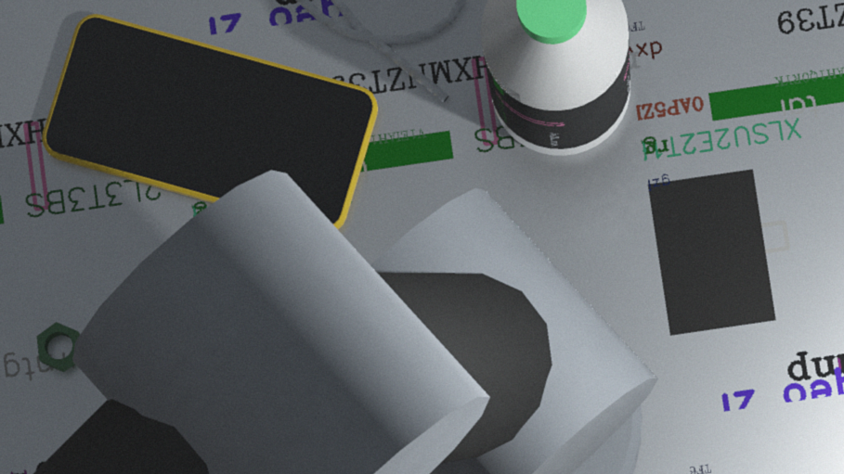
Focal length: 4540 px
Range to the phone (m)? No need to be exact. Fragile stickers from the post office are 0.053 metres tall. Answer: 2.1 metres
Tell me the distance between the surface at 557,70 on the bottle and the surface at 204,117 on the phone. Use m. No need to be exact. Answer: 0.2 metres
